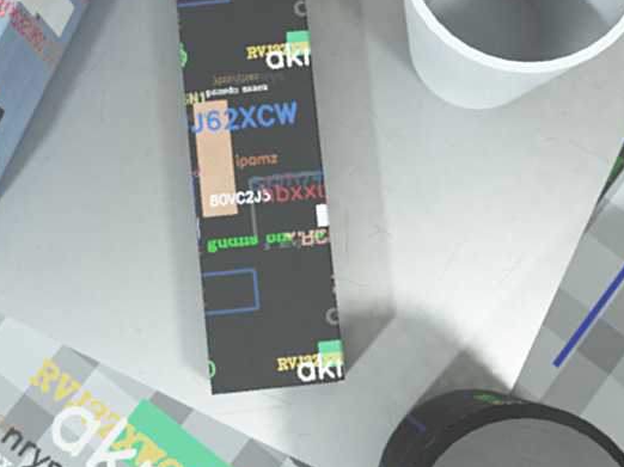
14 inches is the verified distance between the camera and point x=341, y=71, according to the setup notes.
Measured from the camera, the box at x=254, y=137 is 13 inches away.
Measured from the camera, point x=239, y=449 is 14 inches away.
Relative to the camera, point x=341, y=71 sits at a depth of 14 inches.
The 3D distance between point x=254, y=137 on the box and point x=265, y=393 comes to 3 inches.
